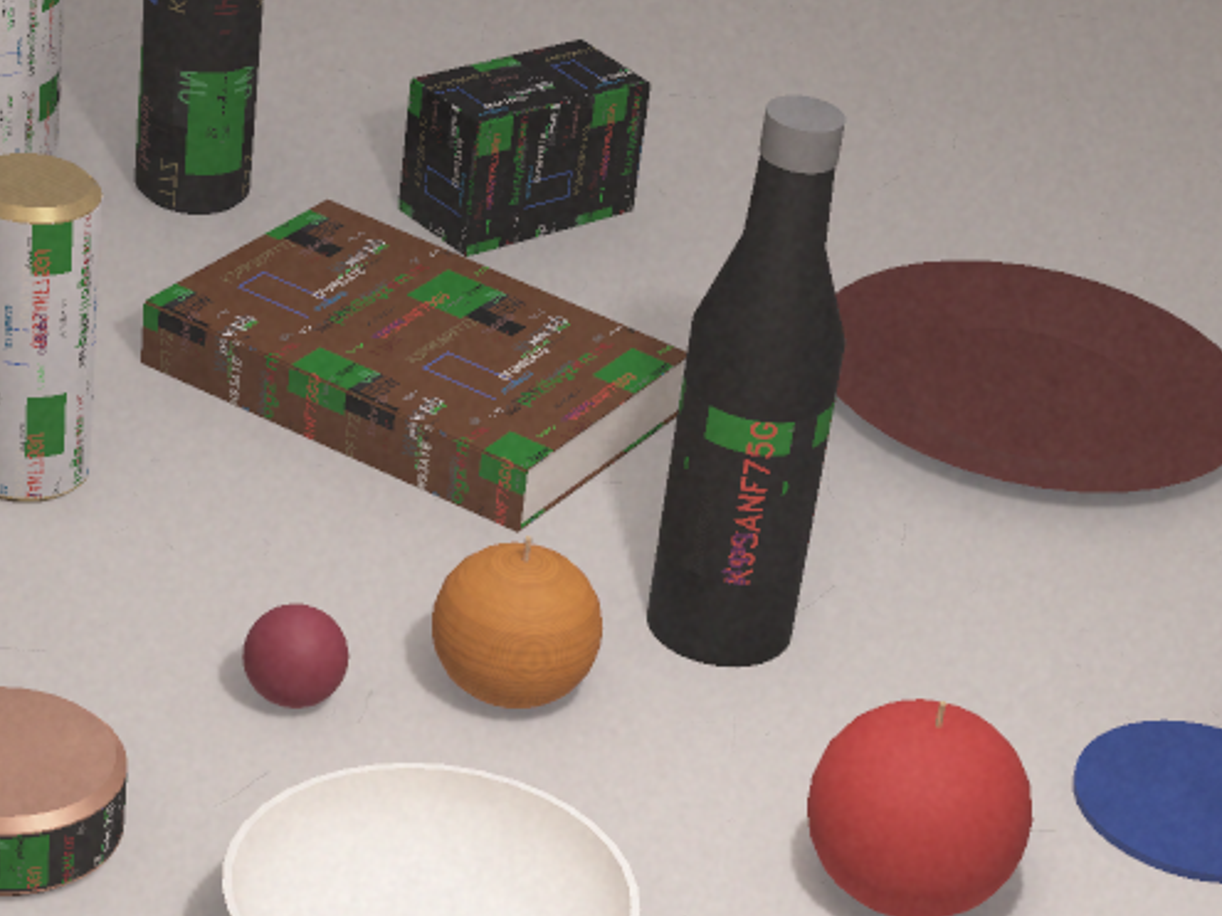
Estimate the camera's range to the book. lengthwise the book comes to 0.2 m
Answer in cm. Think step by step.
Physical size ≈ 20.0 cm (your figure)
Edges: (201, 271), (626, 452)
Size in the image = √((626 - 201)² + (452 - 271)²) = 462 px
Focal length ≈ 3560 px
Distance = focal length × physical size / size in the image = 3560 × 20.0 / 462 = 154.1 cm
